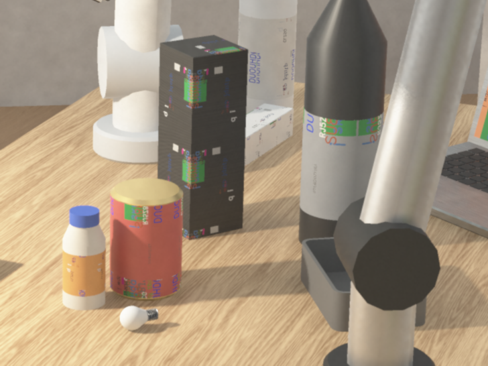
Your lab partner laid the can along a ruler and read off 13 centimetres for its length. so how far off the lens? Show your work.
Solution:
Actual size = 13.0 cm (from the question)
Endpoints: (145, 300), (146, 178)
Size in pixels = sqrt((146 - 145)**2 + (300 - 178)**2) = 122 px
Focal length ~ 1870 px
Distance = focal length * actual size / size in pixels = 1870 * 13.0 / 122 = 199.3 cm
